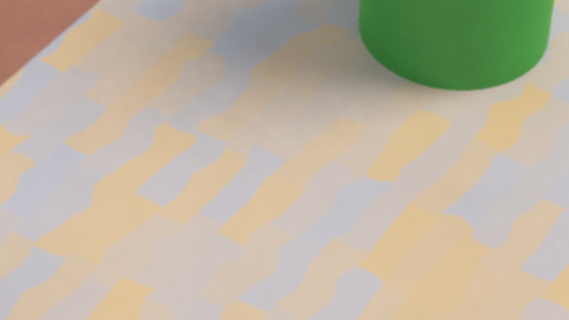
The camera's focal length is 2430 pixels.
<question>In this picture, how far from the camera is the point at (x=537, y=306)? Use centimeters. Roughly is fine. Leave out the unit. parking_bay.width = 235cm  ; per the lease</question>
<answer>68</answer>
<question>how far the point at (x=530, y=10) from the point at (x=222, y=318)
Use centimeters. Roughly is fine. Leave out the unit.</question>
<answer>14</answer>
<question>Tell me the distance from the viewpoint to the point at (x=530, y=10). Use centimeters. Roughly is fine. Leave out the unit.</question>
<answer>73</answer>
